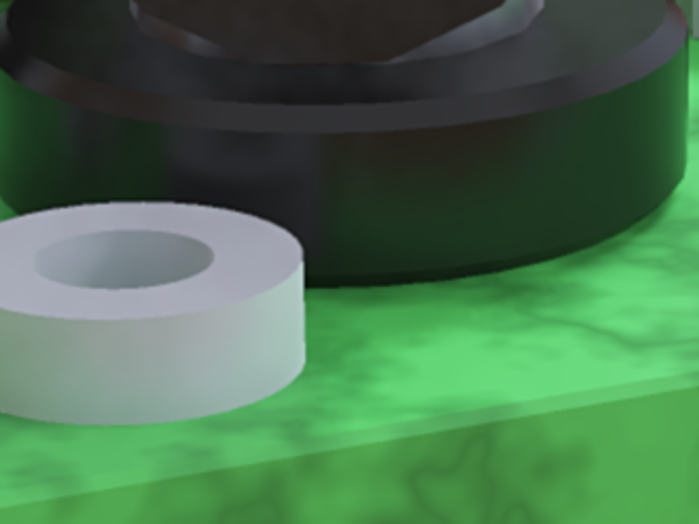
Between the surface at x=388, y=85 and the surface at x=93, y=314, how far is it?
9.3 centimeters
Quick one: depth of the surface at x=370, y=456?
79.5 centimeters
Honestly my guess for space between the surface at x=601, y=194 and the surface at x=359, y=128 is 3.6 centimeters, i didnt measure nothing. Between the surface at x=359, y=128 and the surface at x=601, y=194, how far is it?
5.3 centimeters
